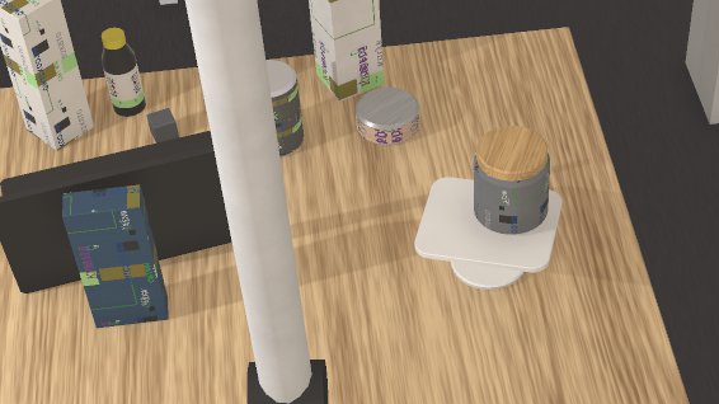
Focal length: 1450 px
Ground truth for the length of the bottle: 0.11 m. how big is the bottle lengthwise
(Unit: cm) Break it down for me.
Physical size ≈ 11.0 cm (as stated)
No estimate is needed, so the answer is 11.0 cm.
